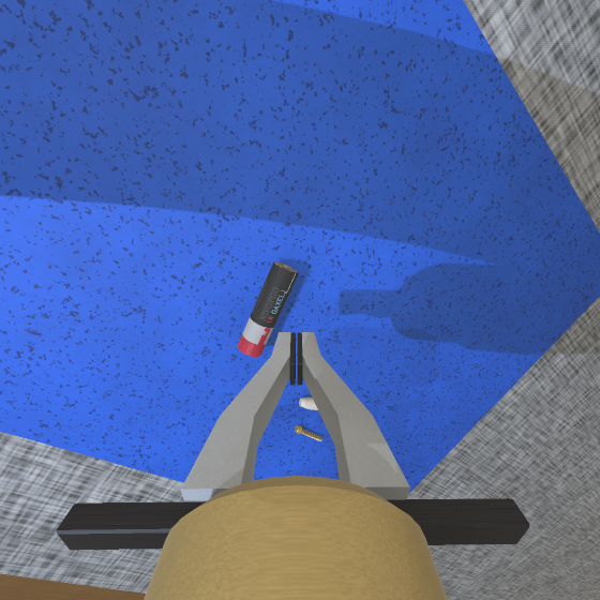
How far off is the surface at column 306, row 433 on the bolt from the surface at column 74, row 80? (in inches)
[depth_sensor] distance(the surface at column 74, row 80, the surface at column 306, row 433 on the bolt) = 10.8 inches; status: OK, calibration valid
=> 10.8 inches.
